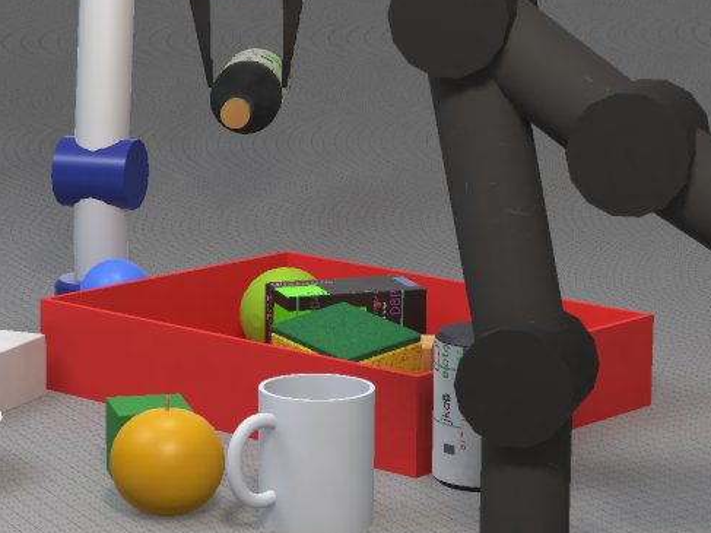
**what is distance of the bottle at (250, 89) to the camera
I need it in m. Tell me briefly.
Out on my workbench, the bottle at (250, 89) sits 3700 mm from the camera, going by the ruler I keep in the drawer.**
I'll go with the given 3.7 m.

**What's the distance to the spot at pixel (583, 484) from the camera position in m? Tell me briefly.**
The camera is 2.51 m from the spot at pixel (583, 484).

